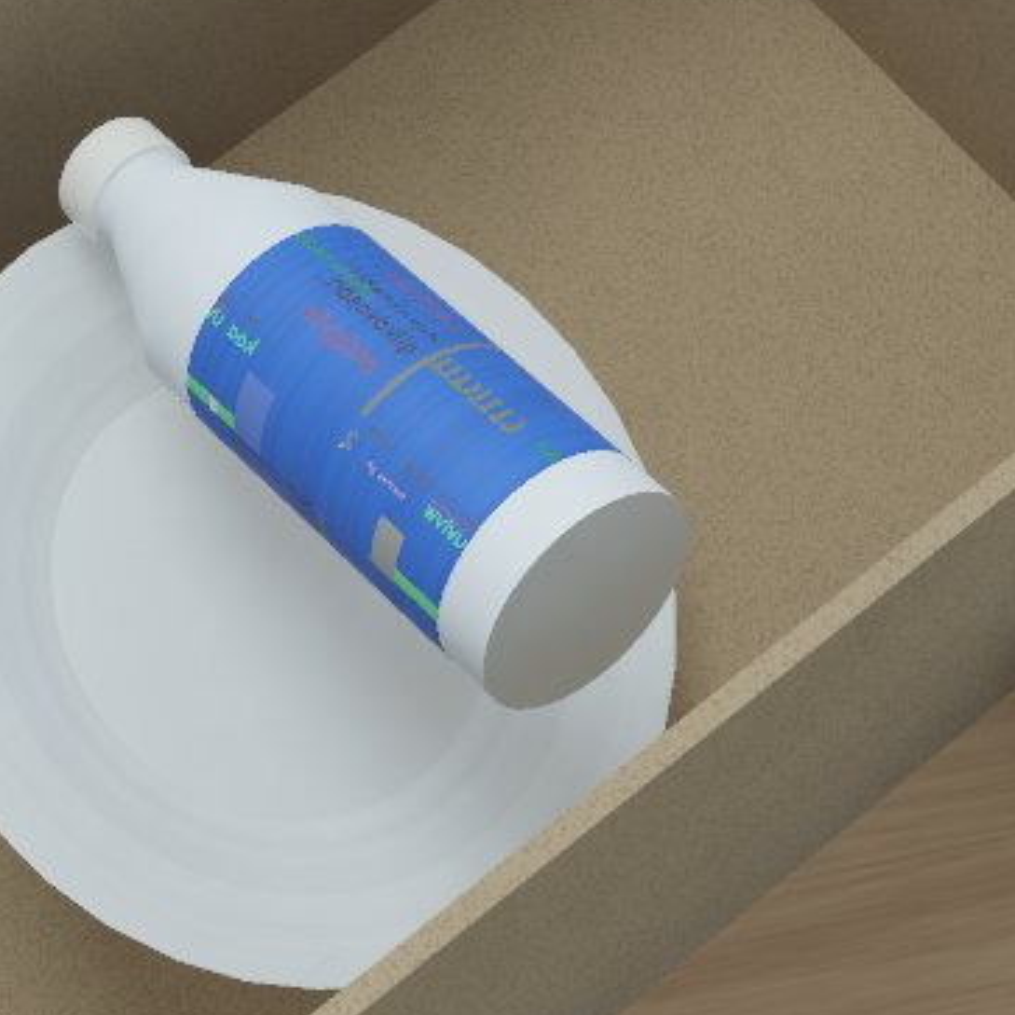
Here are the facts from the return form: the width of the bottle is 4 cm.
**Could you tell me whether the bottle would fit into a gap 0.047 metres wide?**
yep

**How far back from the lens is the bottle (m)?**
roughly 0.484 metres

